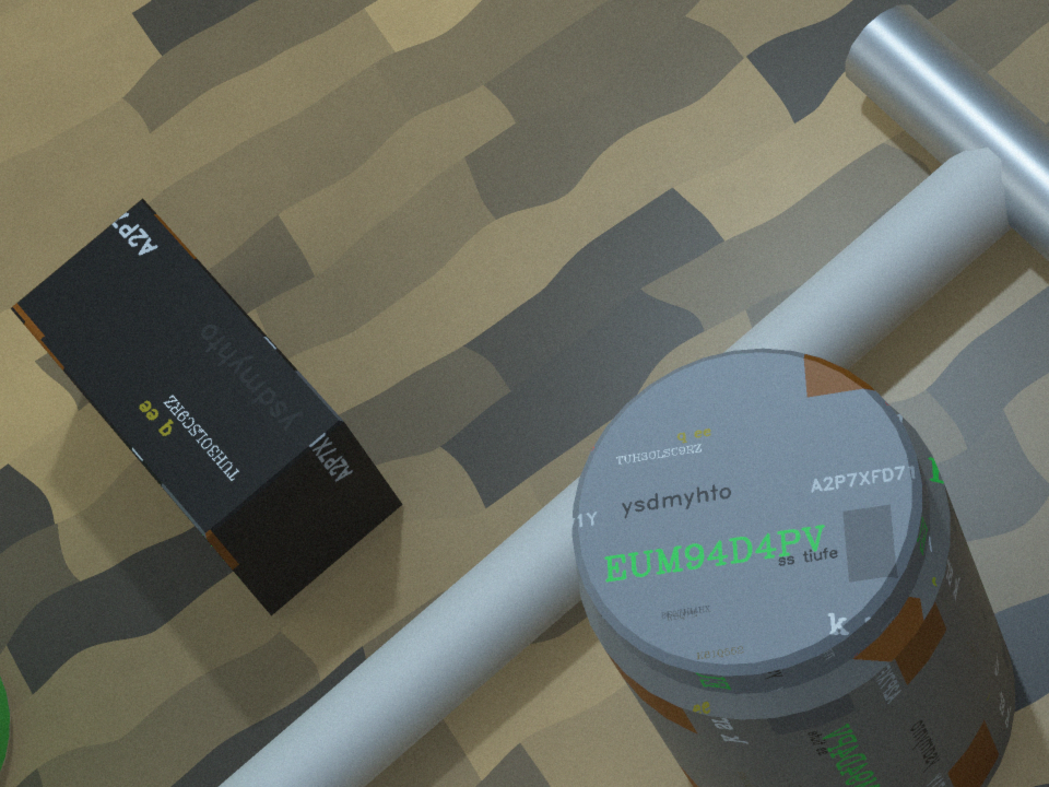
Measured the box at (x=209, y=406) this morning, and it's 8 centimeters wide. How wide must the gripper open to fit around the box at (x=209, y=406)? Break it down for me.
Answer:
Actual size ≈ 8.0 cm (your figure)
So the width is 8.0 cm.
